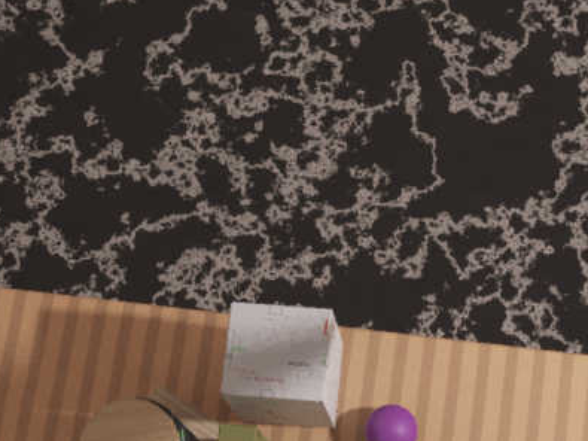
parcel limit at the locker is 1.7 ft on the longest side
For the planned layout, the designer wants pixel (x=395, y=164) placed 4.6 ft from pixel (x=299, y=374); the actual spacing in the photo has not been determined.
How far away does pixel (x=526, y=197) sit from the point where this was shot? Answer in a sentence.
It's roughly 7.6 ft from the lens.
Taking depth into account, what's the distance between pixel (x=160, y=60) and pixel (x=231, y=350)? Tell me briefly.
Around 4.1 ft, point to point.
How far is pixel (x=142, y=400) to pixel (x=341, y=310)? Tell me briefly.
Approximately 3.5 ft.
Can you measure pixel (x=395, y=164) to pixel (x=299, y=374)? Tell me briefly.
About 3.8 ft.
